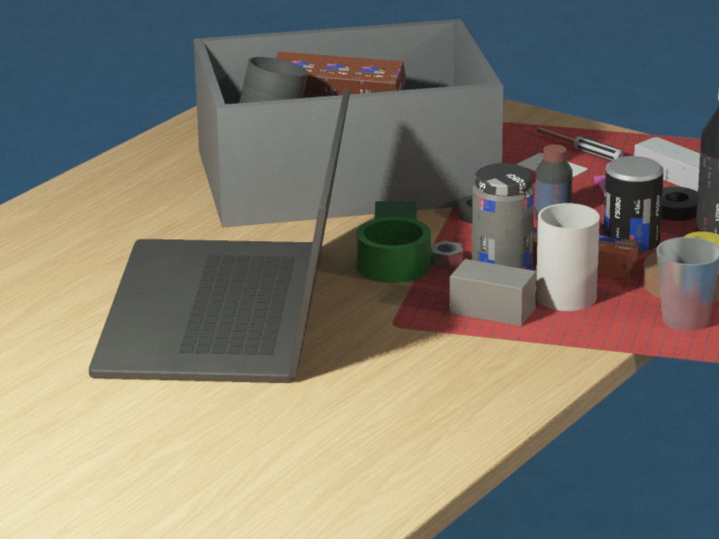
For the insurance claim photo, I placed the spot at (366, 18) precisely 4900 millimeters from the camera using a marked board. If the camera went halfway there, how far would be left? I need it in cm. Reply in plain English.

That comes to 245 cm.

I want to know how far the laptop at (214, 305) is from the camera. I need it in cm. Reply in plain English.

228 cm.

